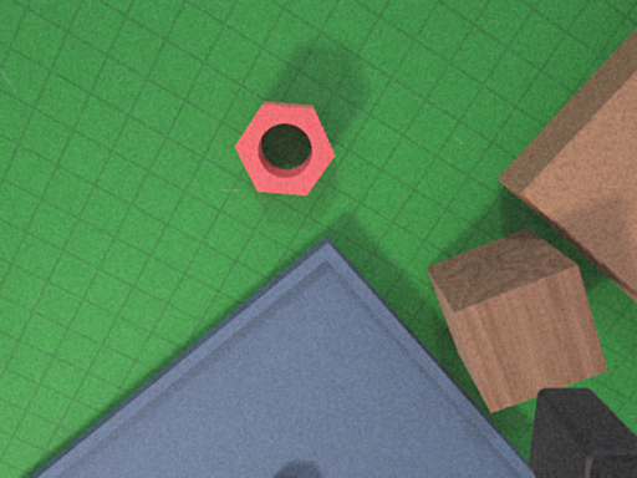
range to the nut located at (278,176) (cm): 20.8
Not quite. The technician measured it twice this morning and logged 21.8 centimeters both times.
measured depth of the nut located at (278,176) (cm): 21.8
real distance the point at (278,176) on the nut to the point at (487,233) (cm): 9.8
